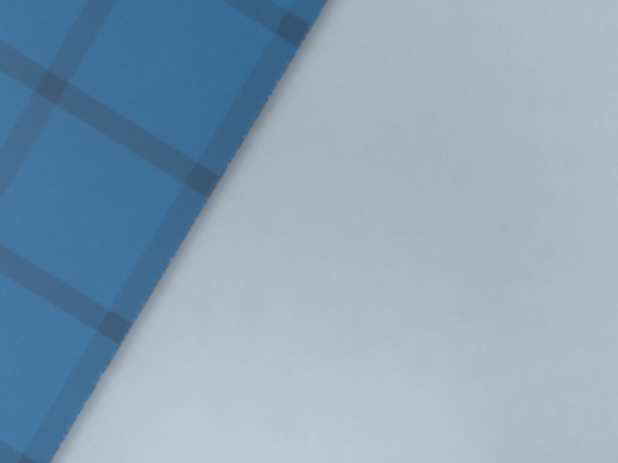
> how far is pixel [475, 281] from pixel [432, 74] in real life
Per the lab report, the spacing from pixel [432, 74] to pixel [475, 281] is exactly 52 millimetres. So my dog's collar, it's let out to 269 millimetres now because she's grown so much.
52 millimetres
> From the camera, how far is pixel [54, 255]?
approx. 232 millimetres
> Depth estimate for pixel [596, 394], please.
approx. 236 millimetres
